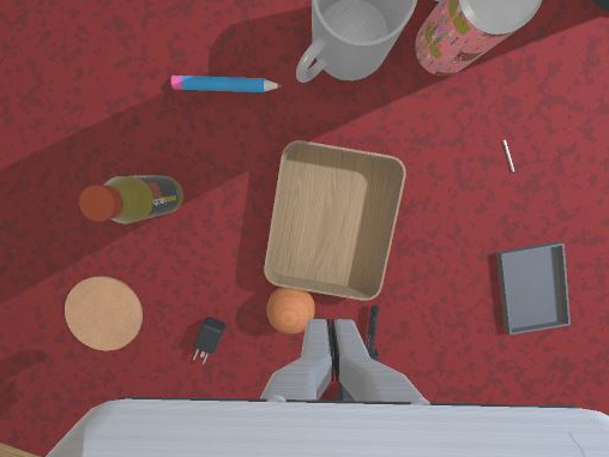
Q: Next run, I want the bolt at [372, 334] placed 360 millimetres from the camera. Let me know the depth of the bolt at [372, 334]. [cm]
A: about 41.8cm
